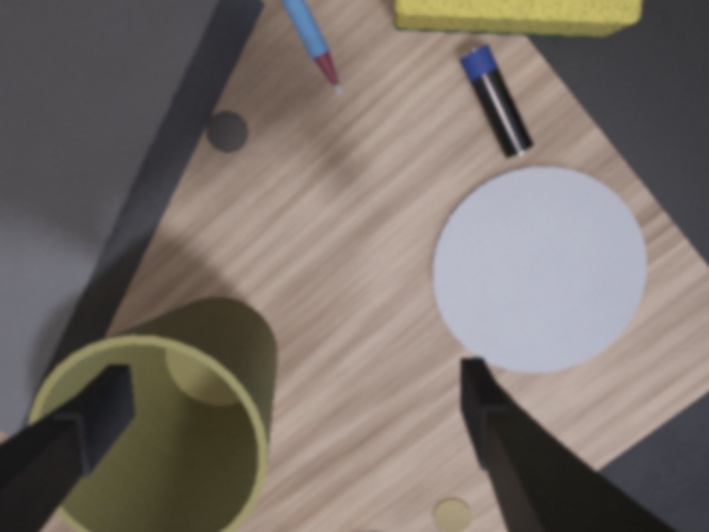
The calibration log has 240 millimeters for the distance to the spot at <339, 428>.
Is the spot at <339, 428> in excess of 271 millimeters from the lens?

no

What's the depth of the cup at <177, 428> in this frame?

Depth: 218 millimeters.

